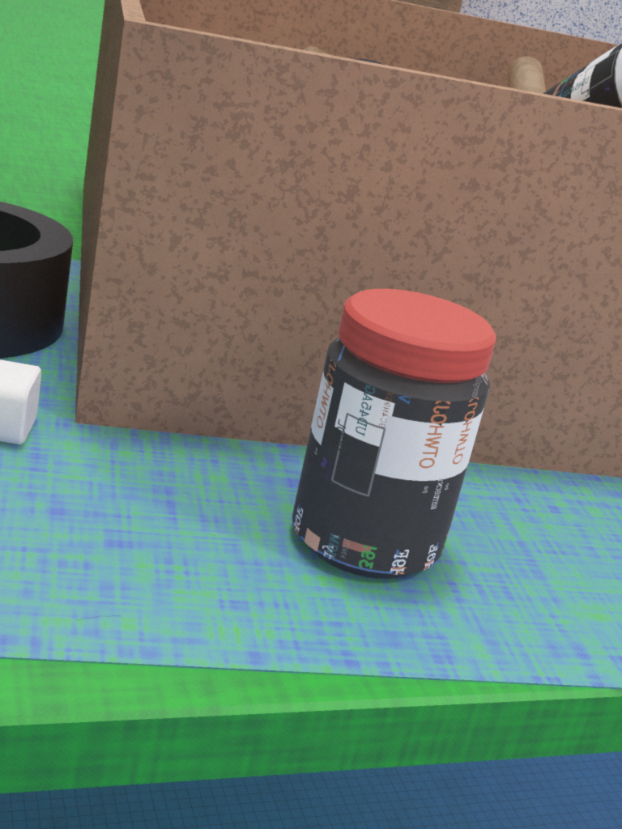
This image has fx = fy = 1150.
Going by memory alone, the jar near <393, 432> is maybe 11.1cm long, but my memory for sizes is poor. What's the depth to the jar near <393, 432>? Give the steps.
Real size ≈ 10.8 cm
Edges: (351, 572), (429, 295)
Size in the image = √((429 − 351)² + (572 − 295)²) = 288 px
Depth = focal length × real size ÷ size in the image = 1150 × 10.8 ÷ 288 = 43.1 cm
